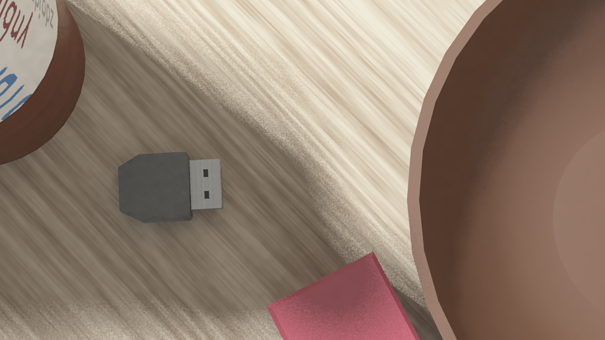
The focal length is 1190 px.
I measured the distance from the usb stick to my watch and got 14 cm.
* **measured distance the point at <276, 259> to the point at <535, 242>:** 7.3 cm
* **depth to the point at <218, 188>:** 33.3 cm
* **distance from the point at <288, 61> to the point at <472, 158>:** 6.3 cm
